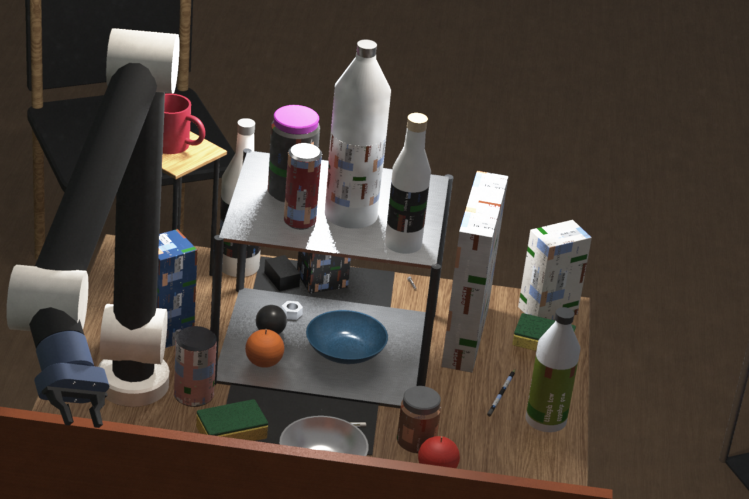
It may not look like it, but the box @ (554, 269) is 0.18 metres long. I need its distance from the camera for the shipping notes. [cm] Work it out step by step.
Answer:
True size = 18.0 cm (as stated)
Opposite edges: (547, 318), (562, 222)
Size in pixels = √((562 − 547)² + (318 − 222)²) = 97 px
Focal length ≈ 1830 px
Distance from the camera = focal length × true size ÷ size in pixels = 1830 × 18.0 ÷ 97 = 339.6 cm
